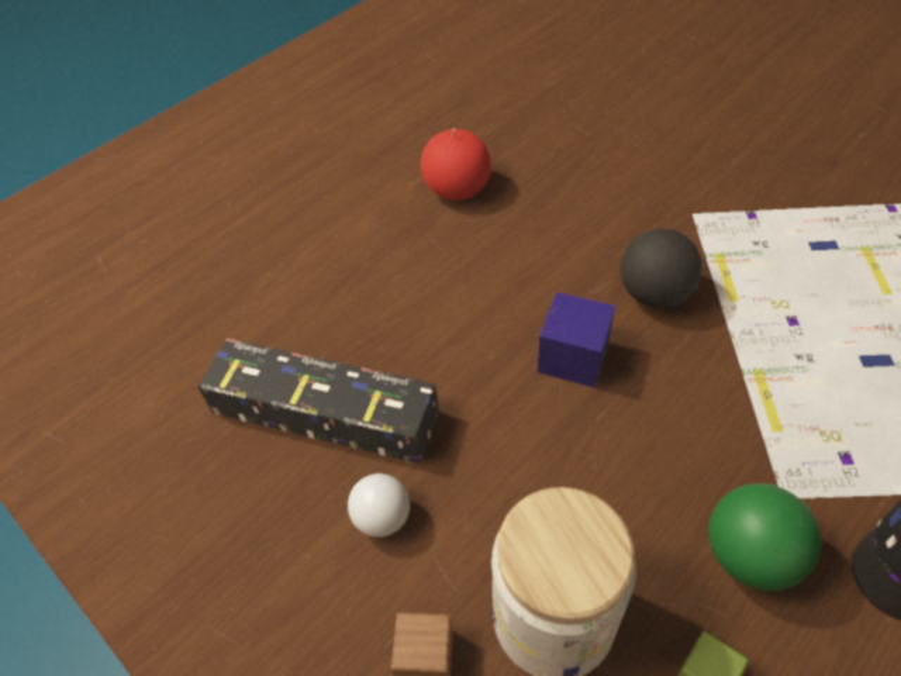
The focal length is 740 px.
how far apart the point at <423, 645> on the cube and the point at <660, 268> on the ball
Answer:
Approx. 0.338 m
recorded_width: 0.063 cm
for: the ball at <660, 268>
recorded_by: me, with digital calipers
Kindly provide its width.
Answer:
About 0.063 m, going by the photo. Is 0.063 cm a typo?
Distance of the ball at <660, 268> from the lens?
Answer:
Approx. 0.595 m
